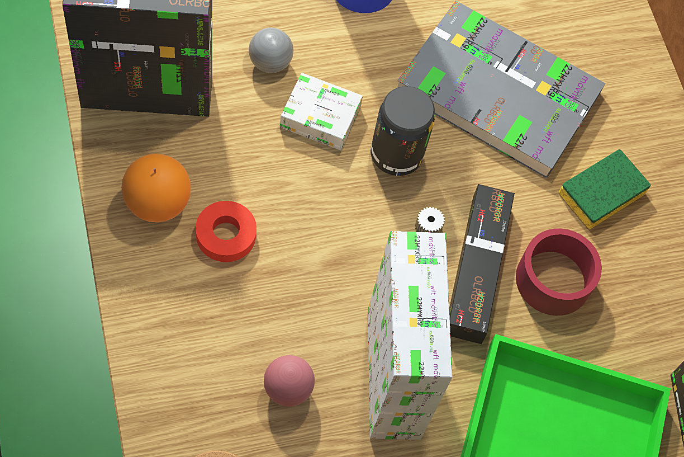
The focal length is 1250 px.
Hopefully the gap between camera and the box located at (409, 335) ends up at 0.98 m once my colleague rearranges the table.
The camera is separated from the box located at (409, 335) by 1.23 m.
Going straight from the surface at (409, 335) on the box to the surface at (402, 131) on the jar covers 0.31 m.
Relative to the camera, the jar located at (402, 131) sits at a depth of 1.45 m.
